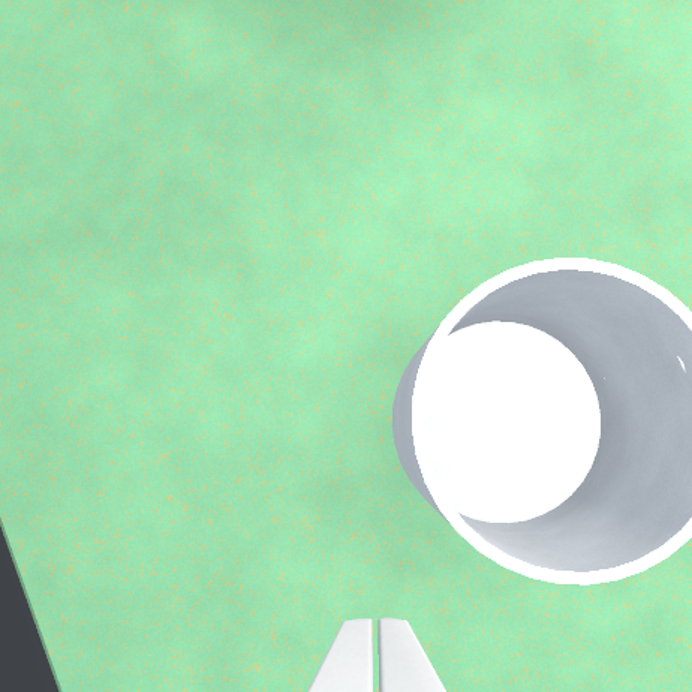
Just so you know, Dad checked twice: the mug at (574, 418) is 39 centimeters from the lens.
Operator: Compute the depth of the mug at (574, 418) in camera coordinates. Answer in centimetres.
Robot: 39 centimeters
